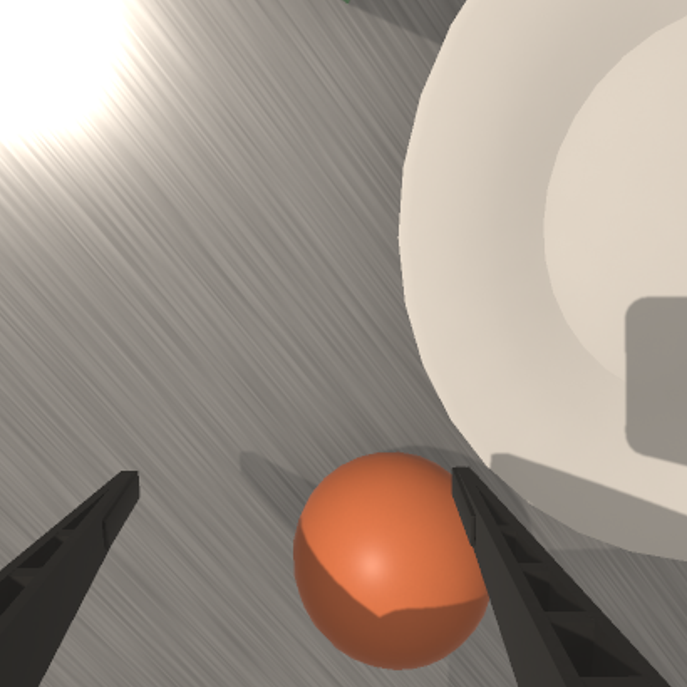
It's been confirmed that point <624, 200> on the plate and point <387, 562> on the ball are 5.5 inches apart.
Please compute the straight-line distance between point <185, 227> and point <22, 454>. 4 inches
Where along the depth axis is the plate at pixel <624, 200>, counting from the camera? 8.3 inches
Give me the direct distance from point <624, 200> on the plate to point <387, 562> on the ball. 5.5 inches
